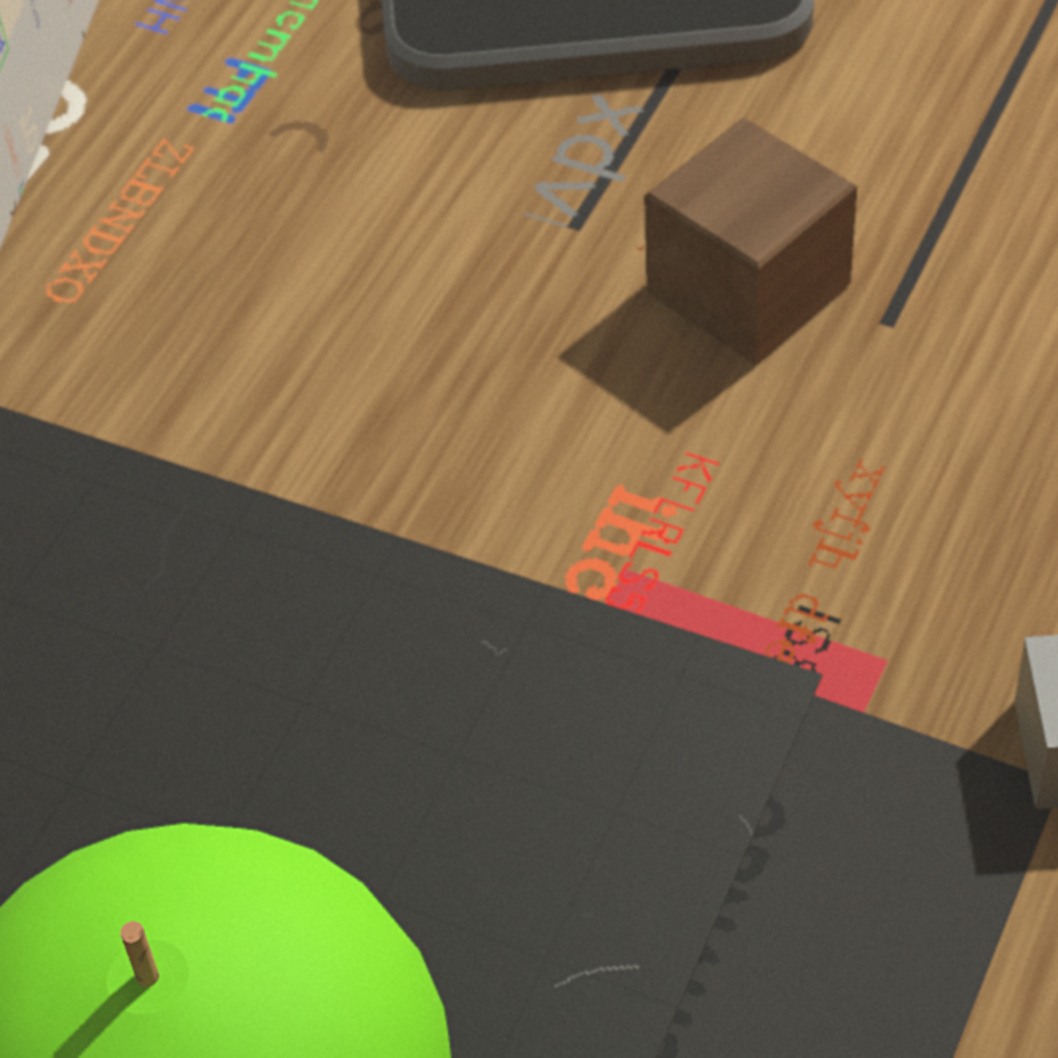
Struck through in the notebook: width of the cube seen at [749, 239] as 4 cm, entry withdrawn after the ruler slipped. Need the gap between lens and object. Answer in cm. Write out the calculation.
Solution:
Actual span ≈ 3.5 cm
Edges: (663, 180), (836, 295)
Span in the image = √((836 − 663)² + (295 − 180)²) = 208 px
Focal length ≈ 2560 px
Distance = focal length × actual span ÷ span in the image = 2560 × 3.5 ÷ 208 = 43.1 cm
